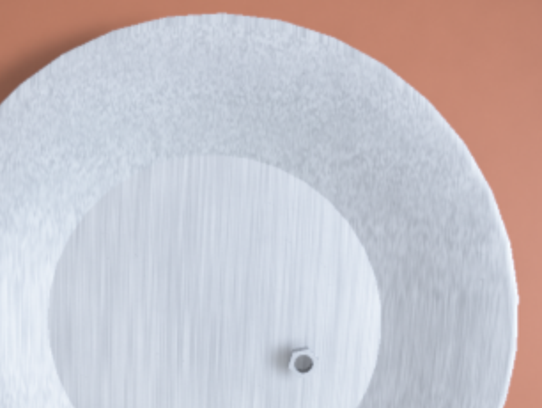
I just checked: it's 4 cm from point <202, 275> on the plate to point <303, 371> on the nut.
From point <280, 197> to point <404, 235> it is 4 cm.
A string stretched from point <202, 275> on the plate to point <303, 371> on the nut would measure 4 cm.
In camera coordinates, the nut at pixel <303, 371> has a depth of 16 cm.
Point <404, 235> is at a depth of 16 cm.
